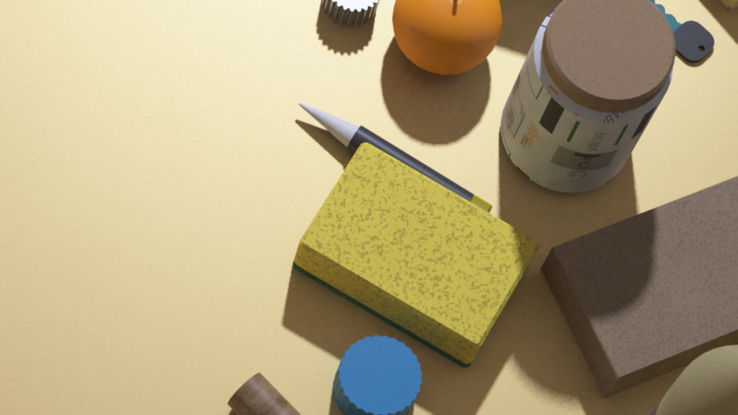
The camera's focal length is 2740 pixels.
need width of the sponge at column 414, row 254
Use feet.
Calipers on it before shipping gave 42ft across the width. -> About 0.3ft, going by the photo. Is 42ft a typo?
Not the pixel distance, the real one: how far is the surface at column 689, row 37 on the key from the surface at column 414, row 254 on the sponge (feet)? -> 0.8ft
